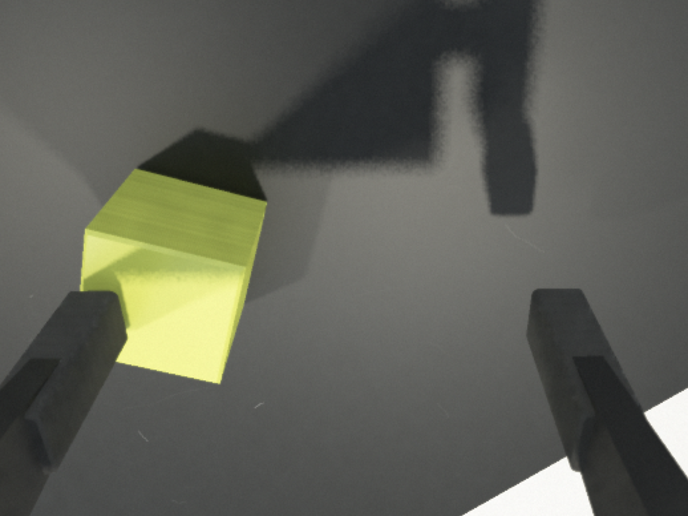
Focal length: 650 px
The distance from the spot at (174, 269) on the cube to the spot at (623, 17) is 10 cm.
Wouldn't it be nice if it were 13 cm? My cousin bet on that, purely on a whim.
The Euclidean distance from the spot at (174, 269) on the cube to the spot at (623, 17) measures 10 cm.
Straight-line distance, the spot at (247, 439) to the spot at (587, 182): 12 cm.
